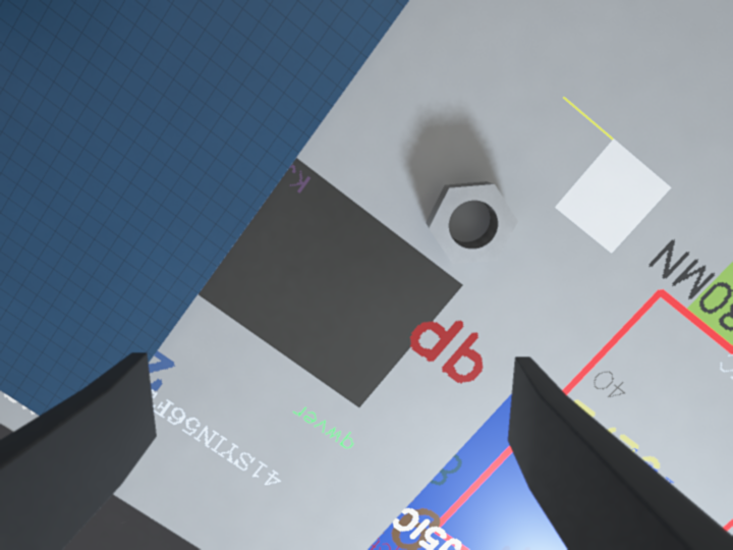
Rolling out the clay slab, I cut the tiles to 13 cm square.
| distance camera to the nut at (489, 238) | 22.1 cm |
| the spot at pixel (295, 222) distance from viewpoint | 23.4 cm |
